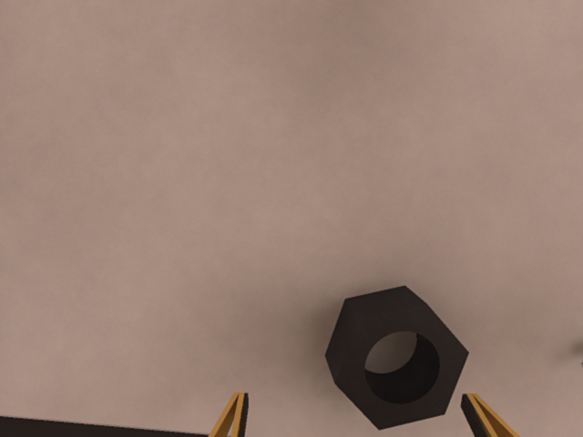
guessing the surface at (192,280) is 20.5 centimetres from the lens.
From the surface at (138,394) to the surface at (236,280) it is 5.3 centimetres.
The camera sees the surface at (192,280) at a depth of 14.9 centimetres.
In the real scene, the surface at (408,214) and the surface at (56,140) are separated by 12 centimetres, point to point.
